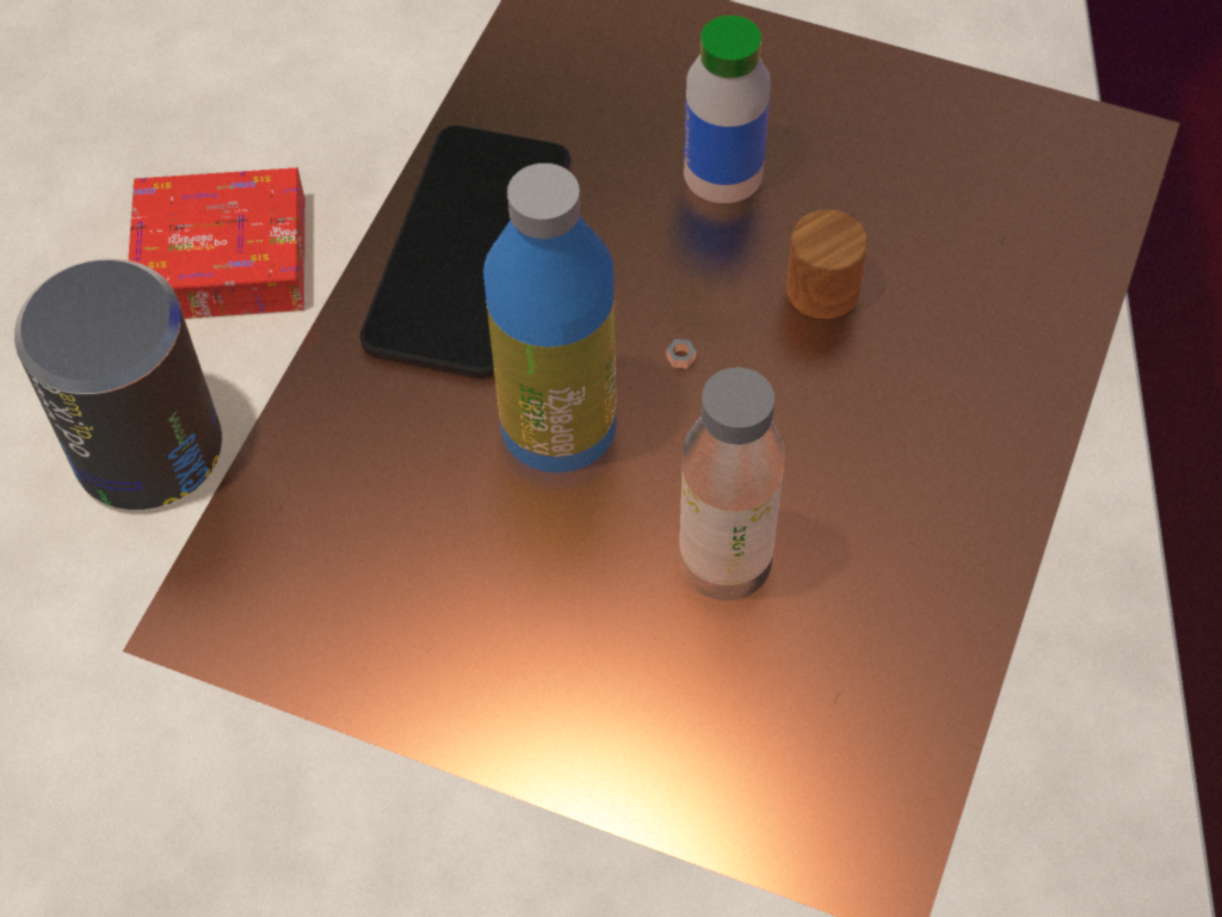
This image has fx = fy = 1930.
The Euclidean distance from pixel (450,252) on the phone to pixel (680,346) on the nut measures 132 millimeters.
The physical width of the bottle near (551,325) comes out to 56 millimeters.
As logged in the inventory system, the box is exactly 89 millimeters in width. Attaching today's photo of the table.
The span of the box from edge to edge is 89 millimeters.
